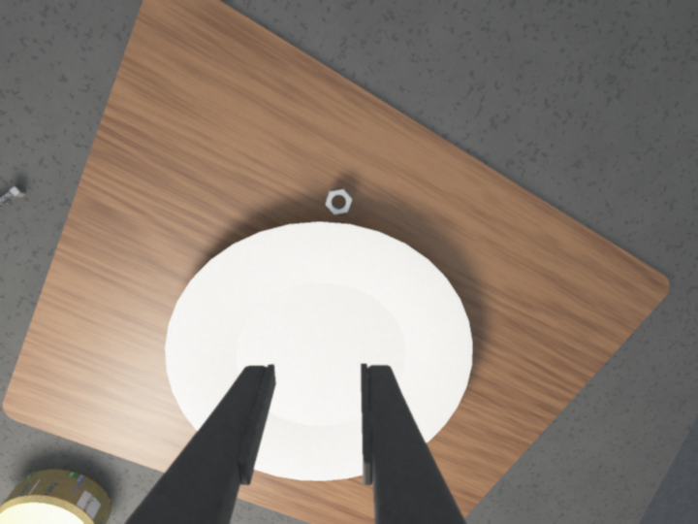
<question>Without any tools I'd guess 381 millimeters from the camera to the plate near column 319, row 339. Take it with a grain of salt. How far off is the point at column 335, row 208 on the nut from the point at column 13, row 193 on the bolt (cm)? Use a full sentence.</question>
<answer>The distance from the point at column 13, row 193 on the bolt to the point at column 335, row 208 on the nut is 21.5 cm.</answer>
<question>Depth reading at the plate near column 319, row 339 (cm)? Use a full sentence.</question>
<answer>Relative to the camera, the plate near column 319, row 339 sits at a depth of 34.3 cm.</answer>
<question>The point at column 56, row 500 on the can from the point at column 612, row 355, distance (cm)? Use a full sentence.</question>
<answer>Measured point to point, the point at column 56, row 500 on the can and the point at column 612, row 355 are 48.2 cm apart.</answer>
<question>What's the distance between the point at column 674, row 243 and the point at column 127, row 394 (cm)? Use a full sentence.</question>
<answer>Taking depth into account, the point at column 674, row 243 and the point at column 127, row 394 are 45.2 cm apart.</answer>
